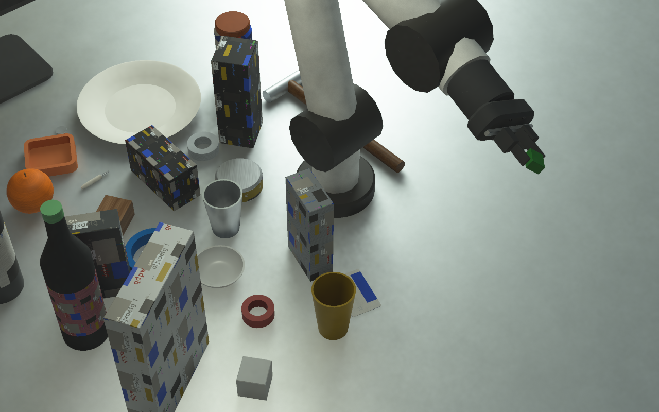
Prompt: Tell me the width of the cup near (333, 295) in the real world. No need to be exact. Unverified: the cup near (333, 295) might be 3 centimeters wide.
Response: about 6 centimeters

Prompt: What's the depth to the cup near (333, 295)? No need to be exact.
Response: about 172 centimeters

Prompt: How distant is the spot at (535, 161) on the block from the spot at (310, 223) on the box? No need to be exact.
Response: about 39 centimeters

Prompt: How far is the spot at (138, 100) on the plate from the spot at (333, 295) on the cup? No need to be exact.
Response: about 63 centimeters

